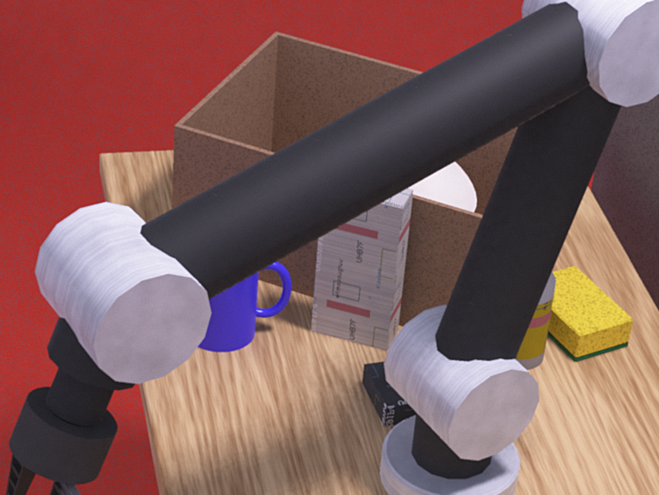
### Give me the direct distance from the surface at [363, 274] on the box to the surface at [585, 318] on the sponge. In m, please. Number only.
0.26

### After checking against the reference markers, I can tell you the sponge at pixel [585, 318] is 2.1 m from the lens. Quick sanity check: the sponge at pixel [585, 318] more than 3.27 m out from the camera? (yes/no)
No

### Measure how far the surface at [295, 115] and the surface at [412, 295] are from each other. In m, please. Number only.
0.37

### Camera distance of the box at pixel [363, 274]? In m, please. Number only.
2.05

